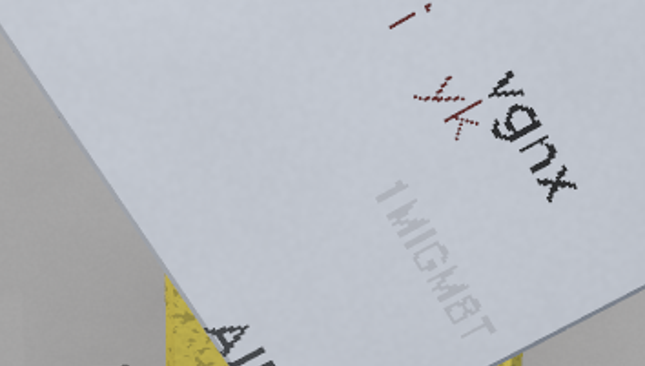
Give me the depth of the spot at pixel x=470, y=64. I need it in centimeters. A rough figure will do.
7

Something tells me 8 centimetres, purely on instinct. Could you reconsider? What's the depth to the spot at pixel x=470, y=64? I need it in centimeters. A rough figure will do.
7

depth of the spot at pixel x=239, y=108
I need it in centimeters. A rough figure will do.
7

